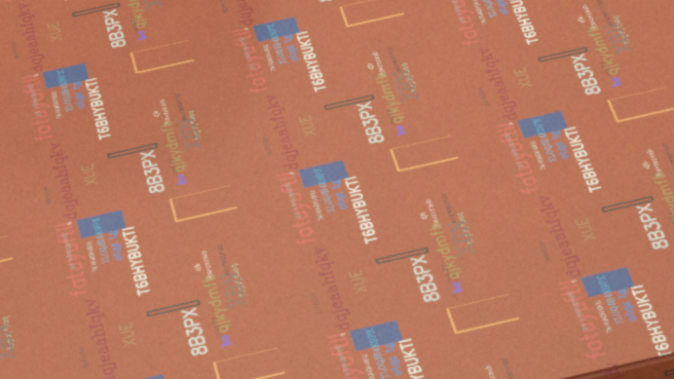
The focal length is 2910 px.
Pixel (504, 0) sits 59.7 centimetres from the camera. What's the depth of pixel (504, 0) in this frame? That's given as 59.7 centimetres.
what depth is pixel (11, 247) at The camera is 55.9 centimetres from pixel (11, 247).
